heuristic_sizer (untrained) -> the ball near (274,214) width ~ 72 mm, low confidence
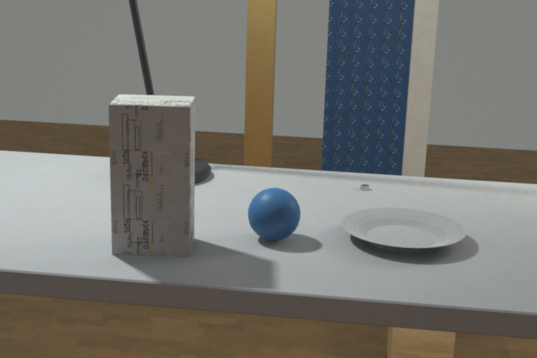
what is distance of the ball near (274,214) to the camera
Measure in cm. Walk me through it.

Physical span: about 6.5 cm
Edges: (255, 195), (292, 232)
Span in the image = sqrt((292 - 255)^2 + (232 - 195)^2) = 52 px
Focal length: about 830 px
Depth = focal length * physical span / span in the image = 830 * 6.5 / 52 = 103.8 cm
